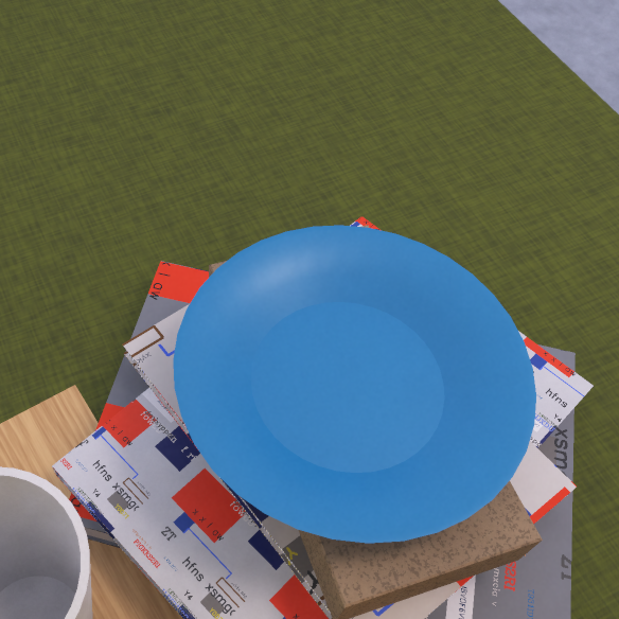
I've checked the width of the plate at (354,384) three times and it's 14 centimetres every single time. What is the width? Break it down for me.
Physical span = 14.0 cm (given)
So the width is 14.0 cm.
